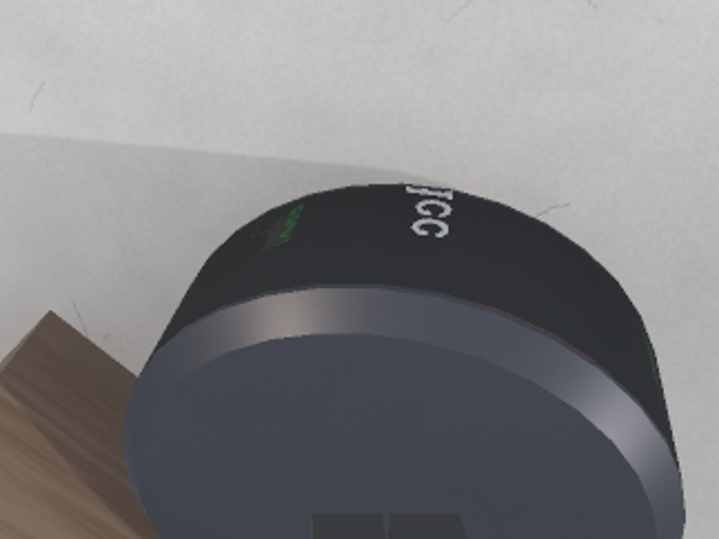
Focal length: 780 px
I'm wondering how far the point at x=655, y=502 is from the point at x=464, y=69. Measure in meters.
0.063 m
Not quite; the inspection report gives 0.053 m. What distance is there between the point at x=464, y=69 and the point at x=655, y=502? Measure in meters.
0.053 m
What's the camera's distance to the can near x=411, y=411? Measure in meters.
0.085 m
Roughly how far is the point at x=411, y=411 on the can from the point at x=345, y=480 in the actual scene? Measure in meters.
0.015 m
